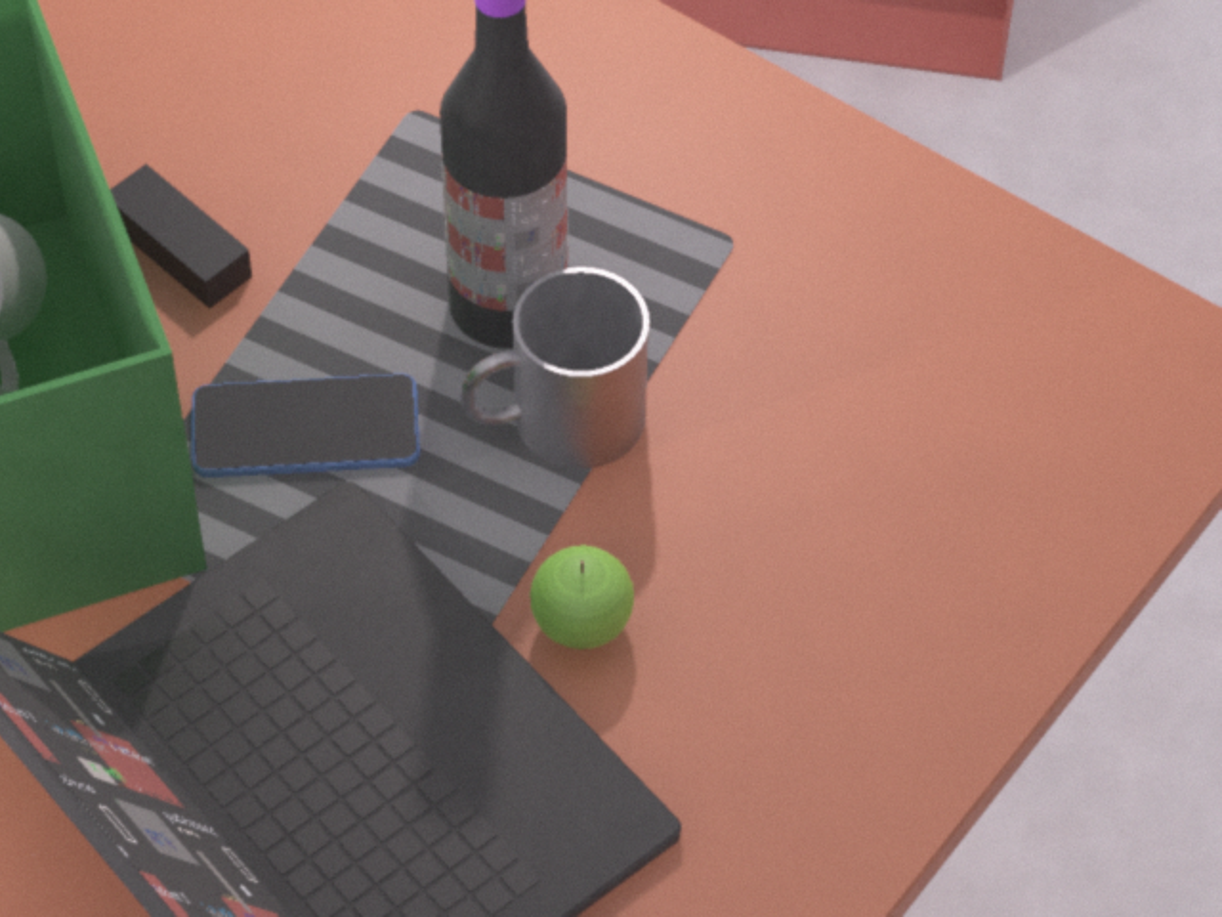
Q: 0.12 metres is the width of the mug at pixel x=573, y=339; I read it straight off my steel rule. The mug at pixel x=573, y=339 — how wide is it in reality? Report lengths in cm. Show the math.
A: True size = 12.0 cm, as given
There's nothing to calculate: the width is 12.0 cm.
